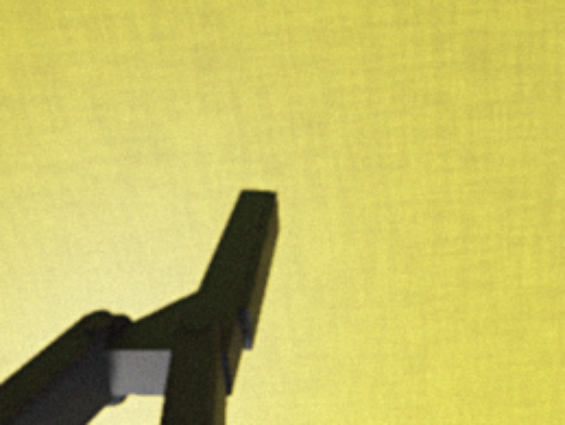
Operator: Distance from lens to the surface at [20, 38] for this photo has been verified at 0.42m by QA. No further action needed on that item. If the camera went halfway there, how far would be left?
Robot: 0.21m
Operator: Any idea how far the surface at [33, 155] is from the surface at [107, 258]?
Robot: 0.074m
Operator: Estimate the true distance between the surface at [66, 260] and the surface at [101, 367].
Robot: 0.378m
